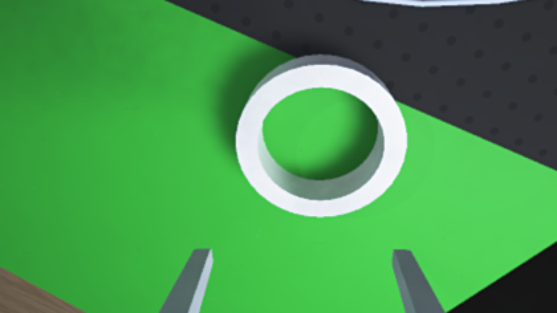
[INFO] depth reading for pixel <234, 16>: 20.6 centimetres
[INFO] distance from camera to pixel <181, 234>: 29.1 centimetres
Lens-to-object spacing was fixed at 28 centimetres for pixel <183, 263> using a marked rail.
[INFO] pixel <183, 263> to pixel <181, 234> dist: 2.7 centimetres
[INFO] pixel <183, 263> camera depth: 28 centimetres
